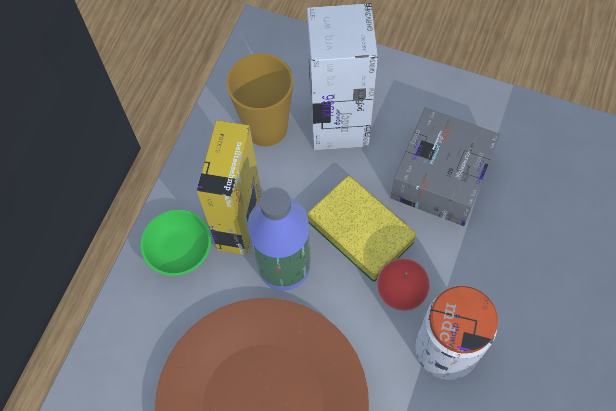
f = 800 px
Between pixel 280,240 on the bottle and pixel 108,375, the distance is 267 millimeters.
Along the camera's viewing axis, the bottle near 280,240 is 809 millimeters out.
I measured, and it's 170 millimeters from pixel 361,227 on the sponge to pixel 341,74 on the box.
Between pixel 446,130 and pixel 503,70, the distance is 860 millimeters.
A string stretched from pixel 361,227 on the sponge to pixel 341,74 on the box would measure 170 millimeters.
